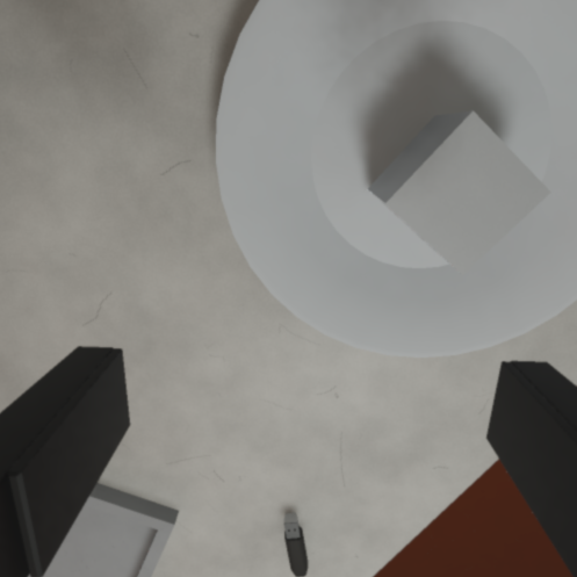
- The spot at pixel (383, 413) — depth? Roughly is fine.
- About 24 cm
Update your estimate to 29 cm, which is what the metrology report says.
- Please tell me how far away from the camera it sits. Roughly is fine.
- 29 cm
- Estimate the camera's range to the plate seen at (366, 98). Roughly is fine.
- About 22 cm
